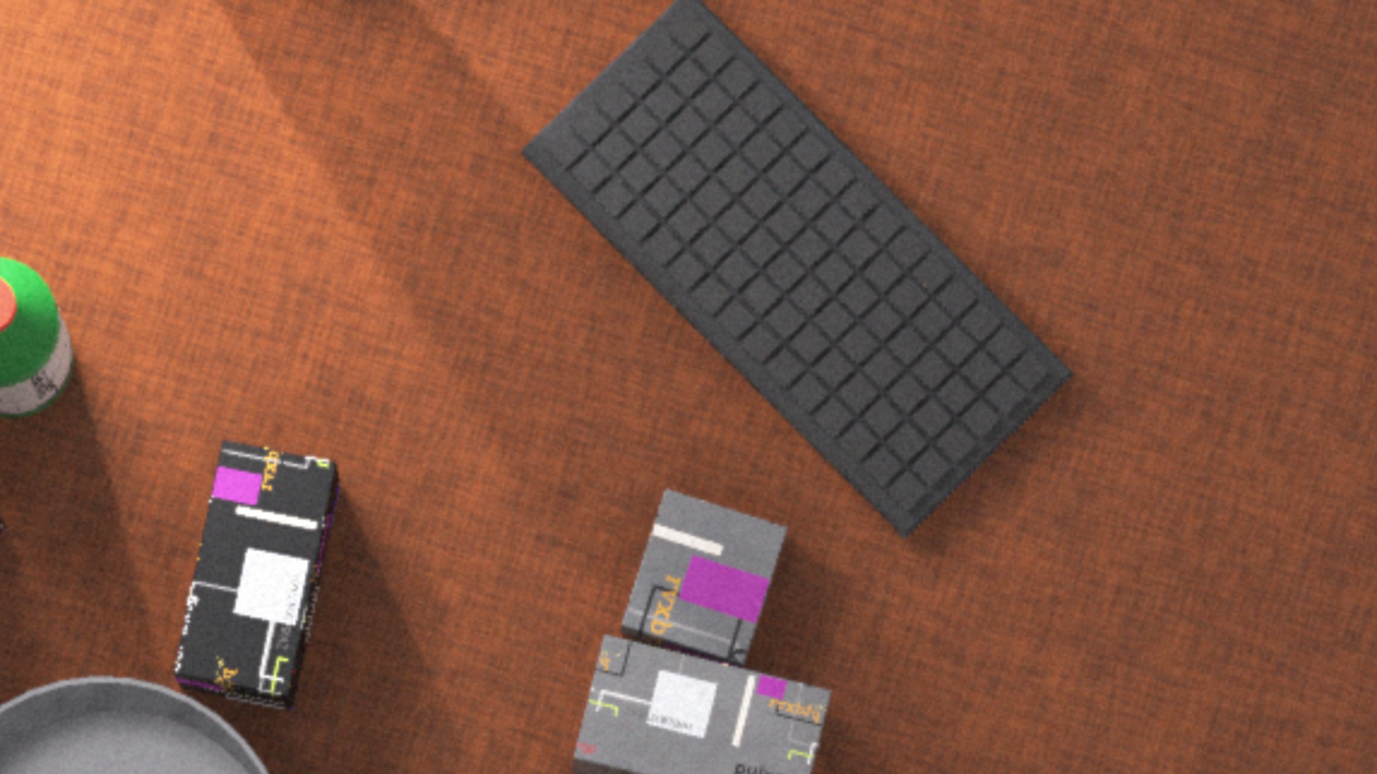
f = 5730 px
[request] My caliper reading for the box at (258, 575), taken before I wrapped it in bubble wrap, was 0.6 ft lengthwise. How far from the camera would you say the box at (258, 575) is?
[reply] 13.7 ft
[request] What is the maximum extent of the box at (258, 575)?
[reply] 0.6 ft
